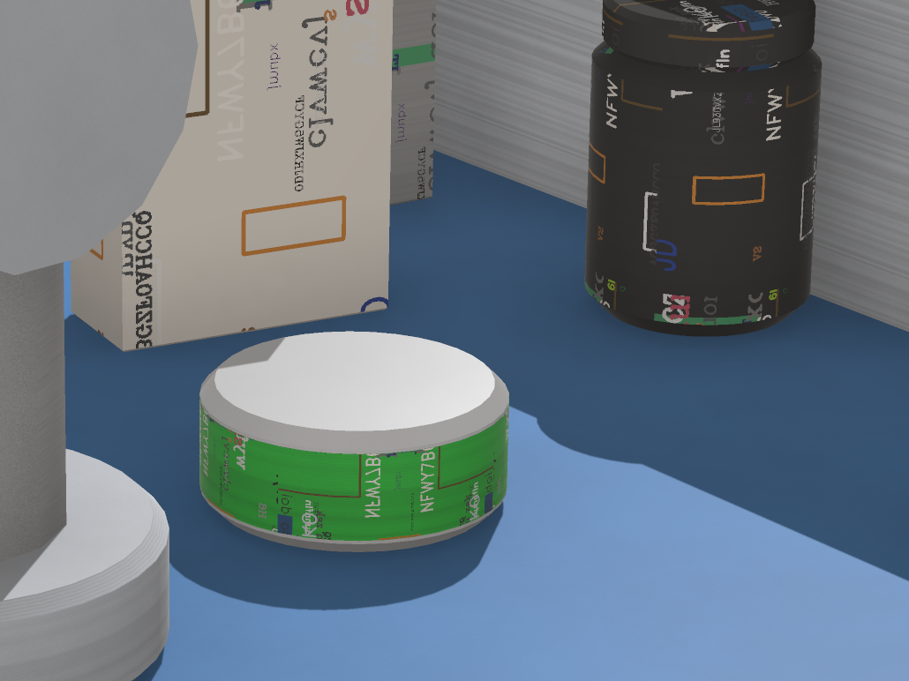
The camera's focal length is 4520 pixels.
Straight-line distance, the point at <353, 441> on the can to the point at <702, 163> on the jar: 0.2 metres.
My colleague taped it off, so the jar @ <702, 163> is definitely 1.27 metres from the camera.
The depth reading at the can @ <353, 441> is 1.13 metres.
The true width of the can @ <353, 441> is 0.08 metres.
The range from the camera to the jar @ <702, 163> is 1.27 metres.
